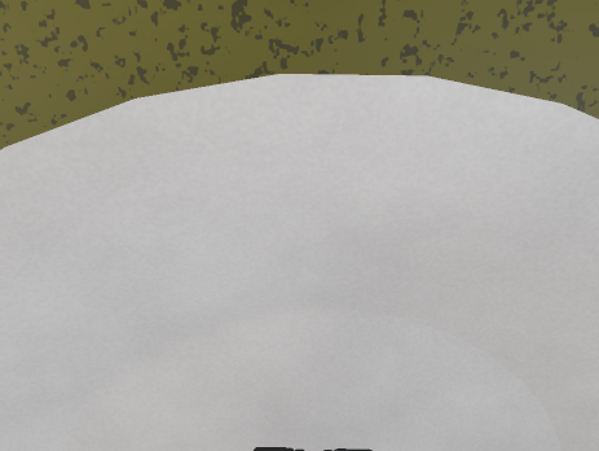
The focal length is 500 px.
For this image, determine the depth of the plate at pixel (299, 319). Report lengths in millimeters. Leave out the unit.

104

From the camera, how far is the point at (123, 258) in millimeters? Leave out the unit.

87

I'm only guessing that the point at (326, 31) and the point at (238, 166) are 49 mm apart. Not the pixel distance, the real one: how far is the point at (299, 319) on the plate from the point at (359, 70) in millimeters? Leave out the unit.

50

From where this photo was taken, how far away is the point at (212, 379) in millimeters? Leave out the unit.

109

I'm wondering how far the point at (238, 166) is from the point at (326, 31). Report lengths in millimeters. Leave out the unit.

30

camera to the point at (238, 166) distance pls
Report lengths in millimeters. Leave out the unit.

77

